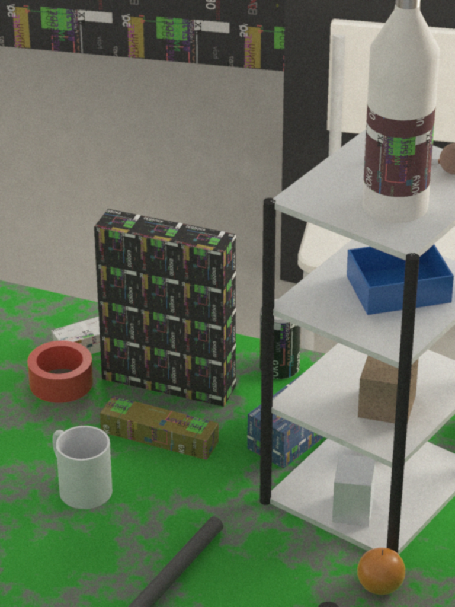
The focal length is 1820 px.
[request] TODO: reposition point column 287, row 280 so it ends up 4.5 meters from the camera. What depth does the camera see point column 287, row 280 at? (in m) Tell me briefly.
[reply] Looks like 4.76 meters.
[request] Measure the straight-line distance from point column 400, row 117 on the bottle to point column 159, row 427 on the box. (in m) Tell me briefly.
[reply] Roughly 0.75 meters.
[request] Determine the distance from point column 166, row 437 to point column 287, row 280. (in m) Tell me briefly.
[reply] Estimated: 1.96 meters.
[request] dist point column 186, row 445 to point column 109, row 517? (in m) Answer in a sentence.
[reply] It comes to 0.18 meters.
